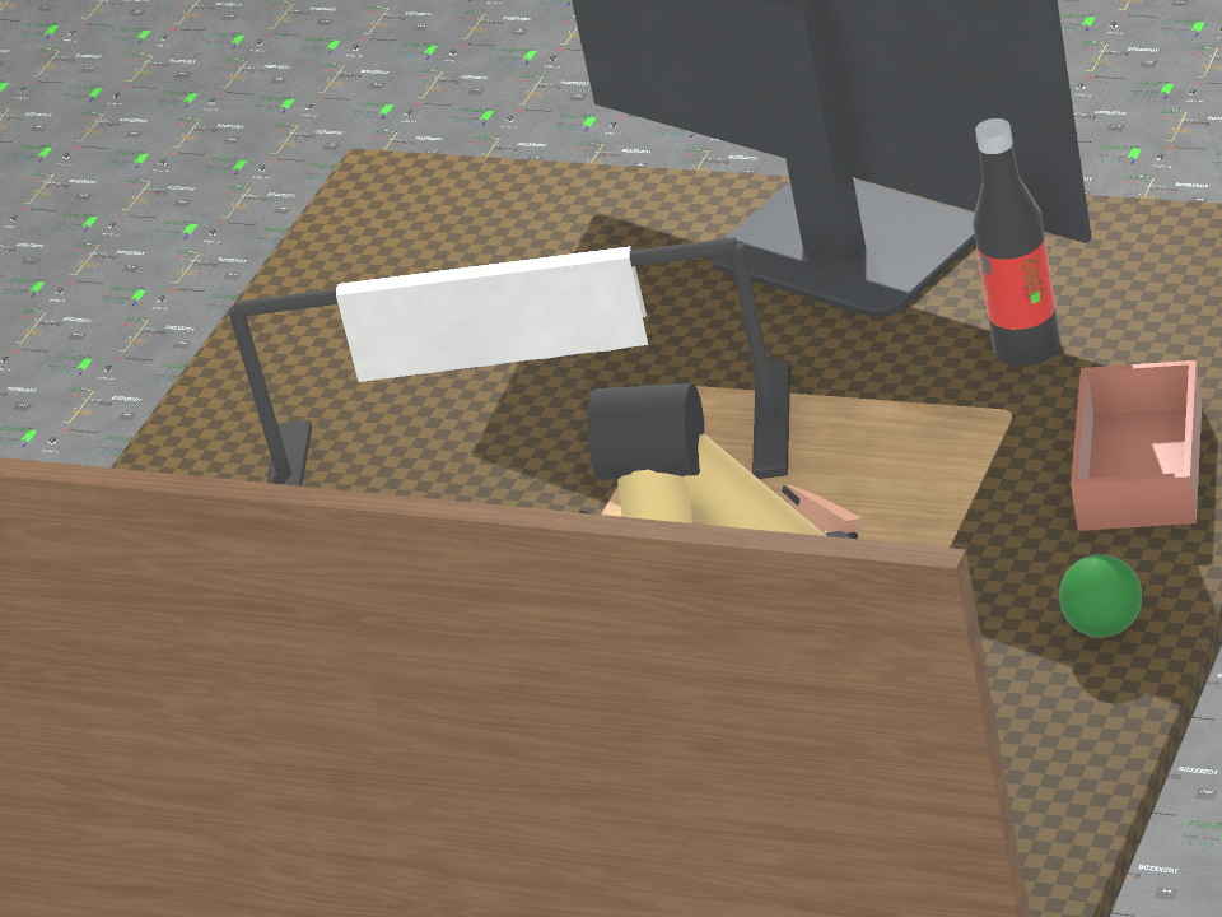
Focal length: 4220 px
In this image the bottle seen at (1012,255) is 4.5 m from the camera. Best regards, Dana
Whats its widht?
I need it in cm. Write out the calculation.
Depth = 450.0 cm (given)
Opposite edges: (976, 247), (1044, 236)
Size in the image = √((1044 - 976)² + (247 - 236)²) = 69 px
Actual size = depth × size in the image / focal length = 450.0 × 69 / 4220 = 7.4 cm
